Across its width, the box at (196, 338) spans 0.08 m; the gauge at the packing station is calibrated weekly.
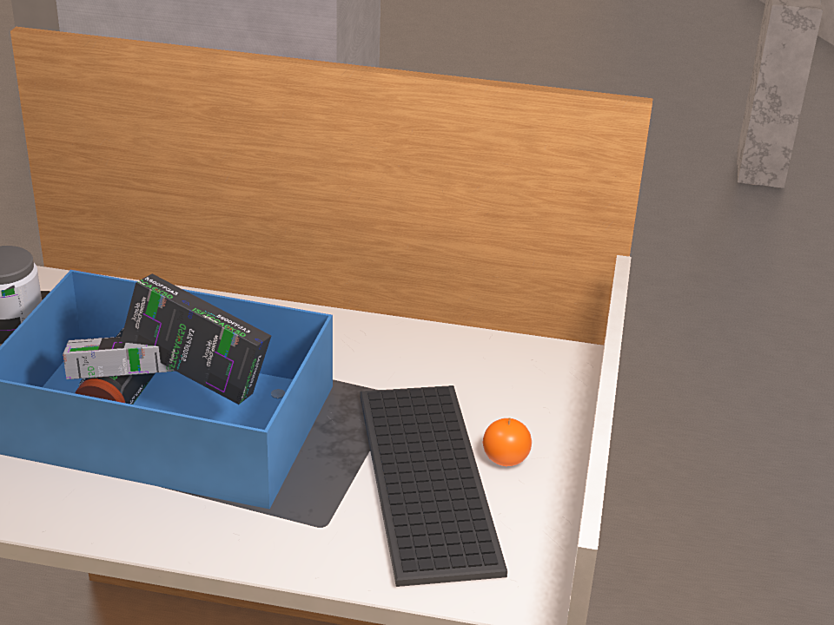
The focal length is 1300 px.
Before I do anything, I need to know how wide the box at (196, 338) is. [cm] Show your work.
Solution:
Real span ≈ 8.0 cm (as stated)
So the width is 8.0 cm.
